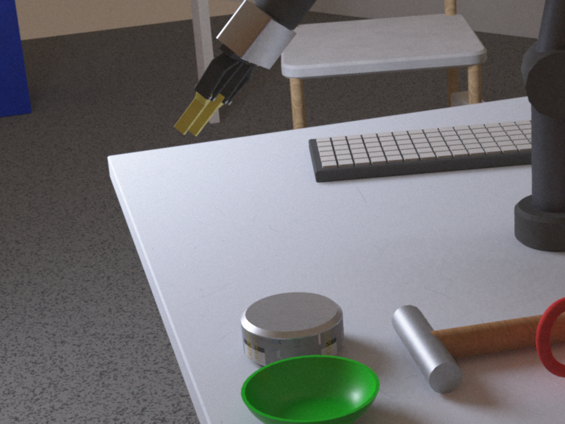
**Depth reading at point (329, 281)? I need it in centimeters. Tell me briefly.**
The camera sees point (329, 281) at a depth of 119.8 cm.

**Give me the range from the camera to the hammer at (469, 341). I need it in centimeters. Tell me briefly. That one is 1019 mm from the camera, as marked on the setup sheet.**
The camera sees the hammer at (469, 341) at a depth of 101.9 cm.

